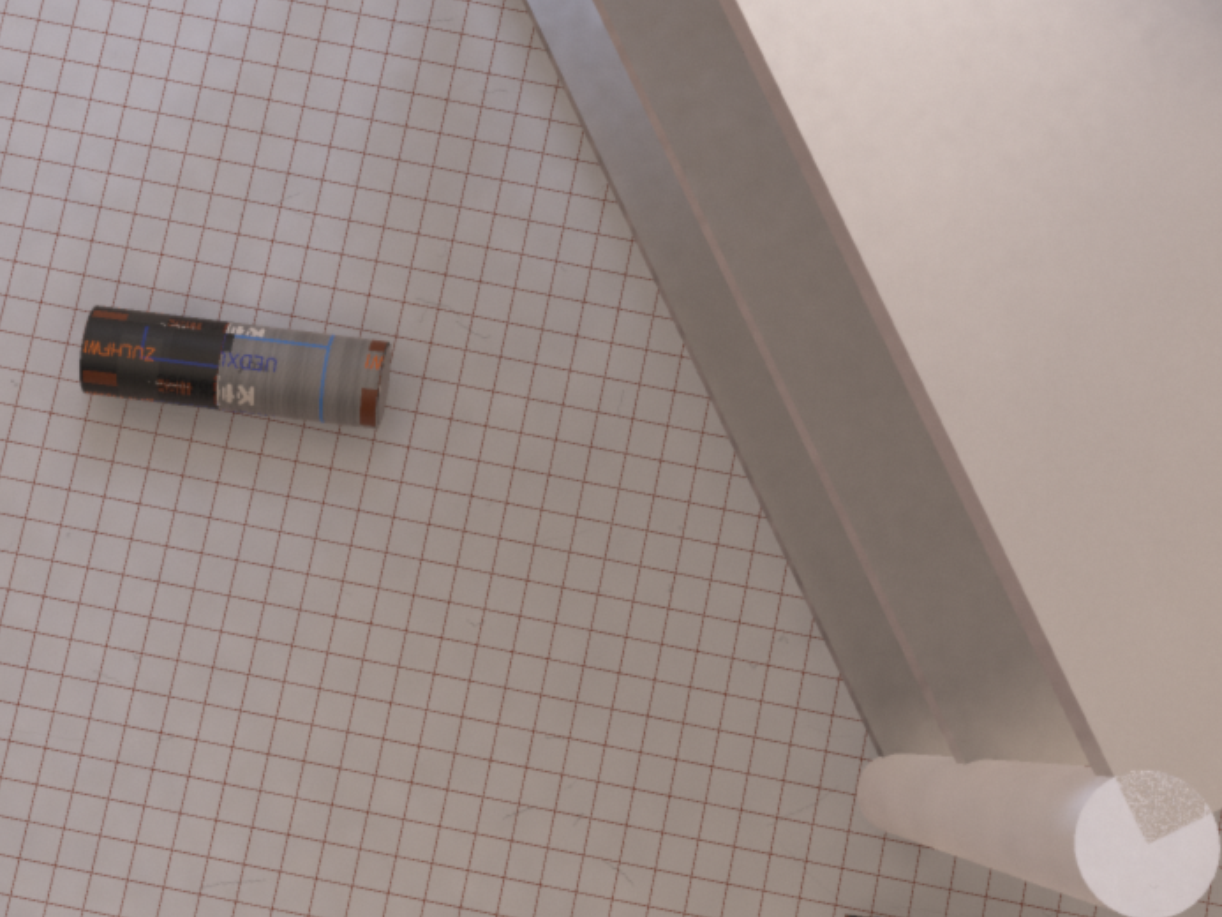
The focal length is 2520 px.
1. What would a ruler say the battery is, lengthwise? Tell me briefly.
The true length of the battery, not its pixel size, is 0.07 meters.
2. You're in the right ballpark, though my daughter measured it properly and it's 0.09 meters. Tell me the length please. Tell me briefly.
The span of the battery along its longest direction is 0.09 meters.
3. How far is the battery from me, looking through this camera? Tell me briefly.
Relative to the camera, the battery sits at a depth of 0.74 meters.
